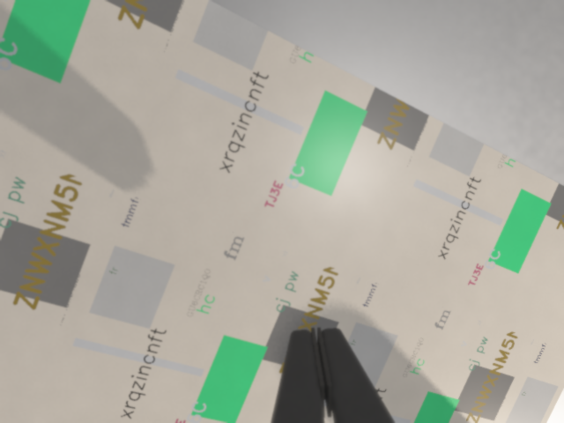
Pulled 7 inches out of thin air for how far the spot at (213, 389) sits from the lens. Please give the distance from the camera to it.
I'd estimate 6 inches.
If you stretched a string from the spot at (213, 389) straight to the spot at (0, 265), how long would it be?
3 inches
